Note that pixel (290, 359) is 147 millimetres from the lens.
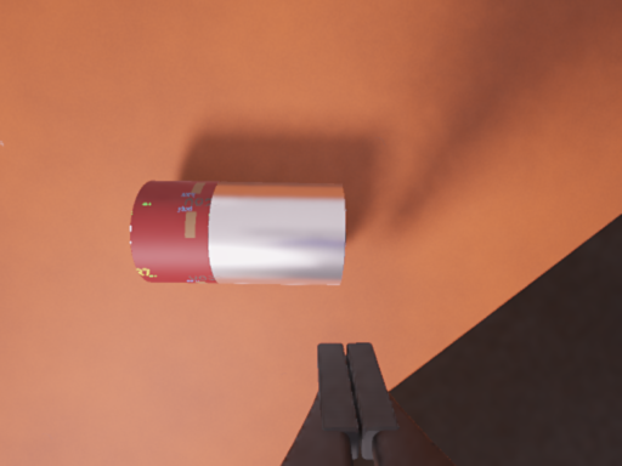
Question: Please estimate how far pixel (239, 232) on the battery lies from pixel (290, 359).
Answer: about 69 millimetres

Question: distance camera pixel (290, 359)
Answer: 147 millimetres

